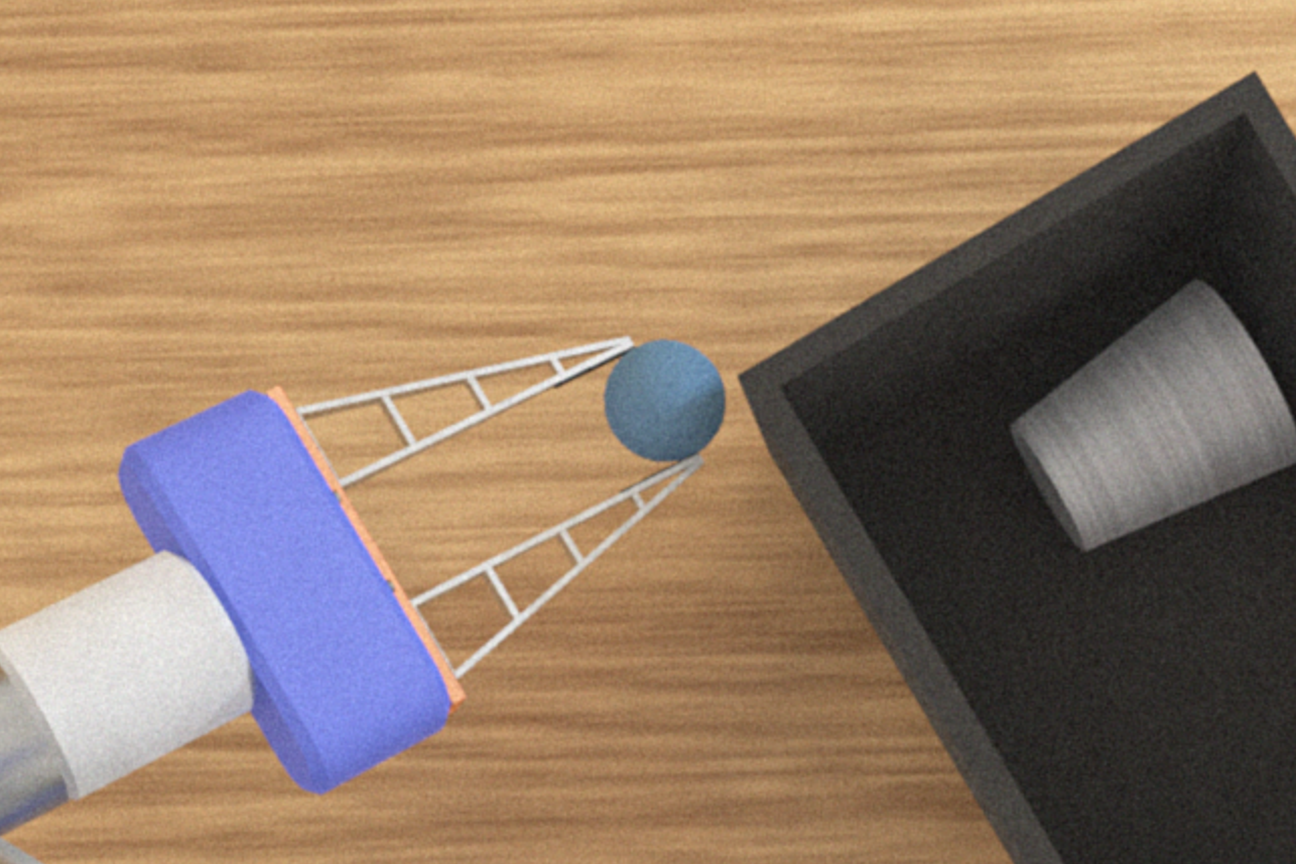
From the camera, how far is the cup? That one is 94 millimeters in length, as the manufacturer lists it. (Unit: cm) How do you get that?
Real size = 9.4 cm (as stated)
Edges: (1038, 486), (1263, 361)
Size in the image = sqrt((1263 - 1038)^2 + (486 - 361)^2) = 257 px
Focal length ≈ 2690 px
Depth = focal length * real size / size in the image = 2690 * 9.4 / 257 = 98.4 cm
